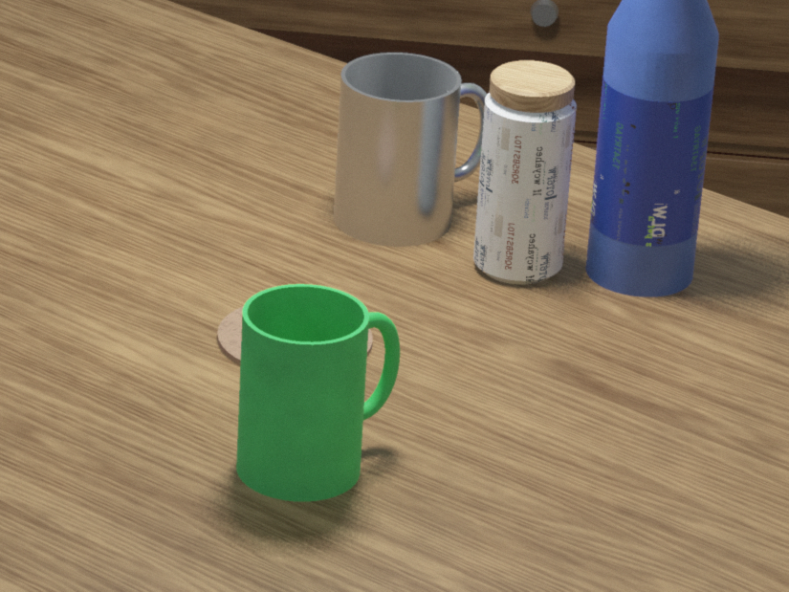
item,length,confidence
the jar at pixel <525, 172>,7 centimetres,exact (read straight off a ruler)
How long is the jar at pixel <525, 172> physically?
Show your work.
Actual size = 7.0 cm (your figure)
So the length is 7.0 cm.
